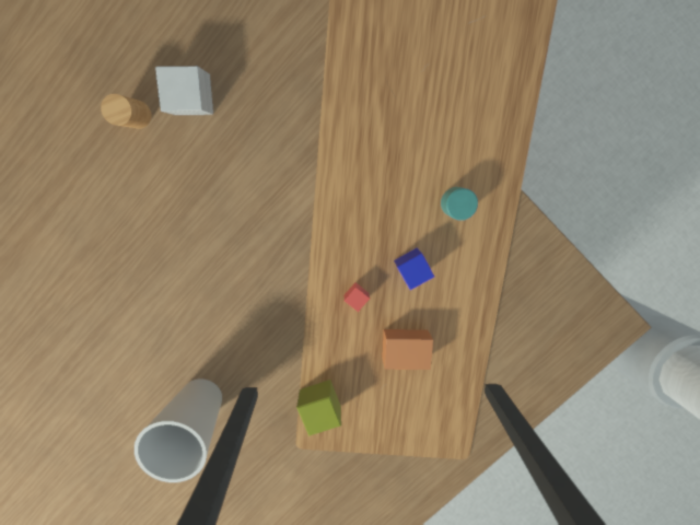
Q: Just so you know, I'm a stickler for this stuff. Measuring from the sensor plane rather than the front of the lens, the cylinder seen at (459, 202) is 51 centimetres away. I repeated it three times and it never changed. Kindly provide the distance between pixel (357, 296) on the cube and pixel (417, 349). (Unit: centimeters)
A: around 10.7 cm
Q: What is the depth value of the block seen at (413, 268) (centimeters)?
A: around 52.4 cm
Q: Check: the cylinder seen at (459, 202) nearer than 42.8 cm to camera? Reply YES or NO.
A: NO
